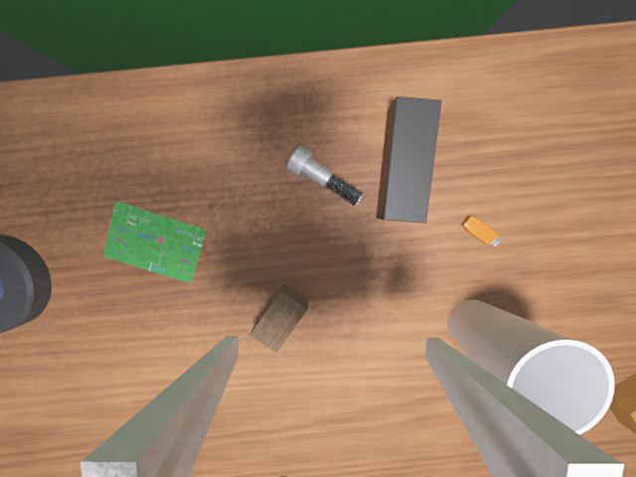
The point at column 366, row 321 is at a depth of 27 cm.
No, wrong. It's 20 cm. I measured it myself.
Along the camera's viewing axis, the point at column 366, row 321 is 20 cm out.
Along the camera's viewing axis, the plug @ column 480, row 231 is 19 cm out.
